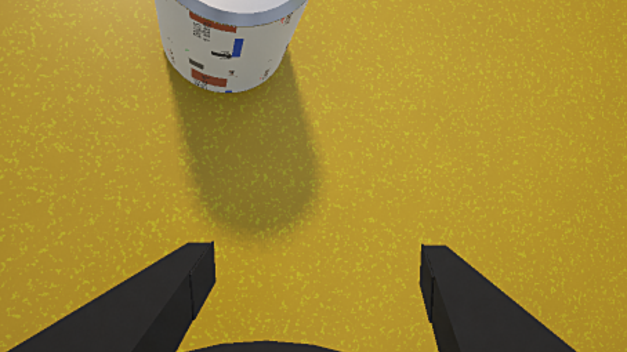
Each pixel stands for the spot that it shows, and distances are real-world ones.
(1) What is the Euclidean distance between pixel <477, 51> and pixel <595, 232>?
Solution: Just about 0.16 m.
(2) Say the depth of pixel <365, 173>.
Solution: It's 0.34 m away.
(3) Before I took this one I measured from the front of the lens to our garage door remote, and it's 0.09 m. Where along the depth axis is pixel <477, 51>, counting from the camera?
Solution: It's roughly 0.37 m from the lens.
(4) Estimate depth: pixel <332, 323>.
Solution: Its depth is about 0.32 m.
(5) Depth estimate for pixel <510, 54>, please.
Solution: I'd estimate 0.37 m.
